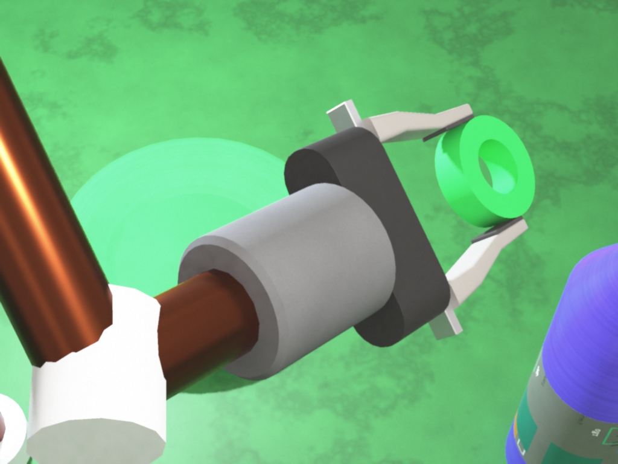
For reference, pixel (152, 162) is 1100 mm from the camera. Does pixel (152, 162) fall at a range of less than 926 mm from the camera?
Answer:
no
